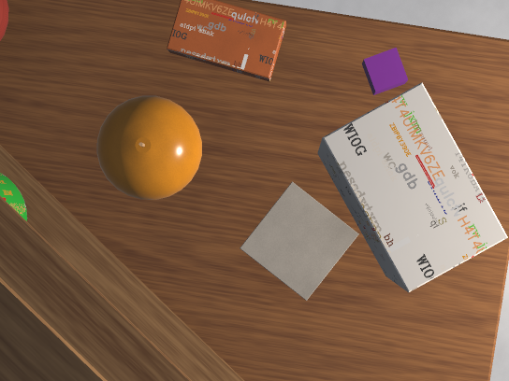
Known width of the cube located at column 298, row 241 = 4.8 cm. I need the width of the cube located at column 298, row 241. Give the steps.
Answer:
Actual size = 4.8 cm (given)
So the width is 4.8 cm.
